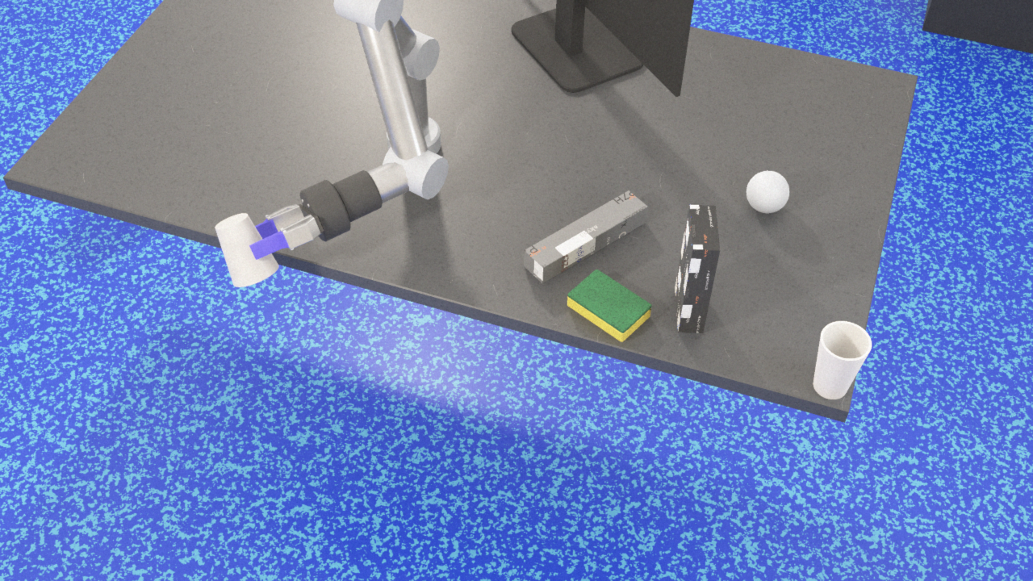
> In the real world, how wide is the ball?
0.06 m
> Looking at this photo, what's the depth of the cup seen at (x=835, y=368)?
1.62 m
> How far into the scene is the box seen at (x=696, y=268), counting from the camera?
1.65 m
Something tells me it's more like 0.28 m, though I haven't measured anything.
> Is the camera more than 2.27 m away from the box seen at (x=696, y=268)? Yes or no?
No
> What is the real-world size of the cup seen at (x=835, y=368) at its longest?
0.11 m
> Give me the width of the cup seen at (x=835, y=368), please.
0.06 m
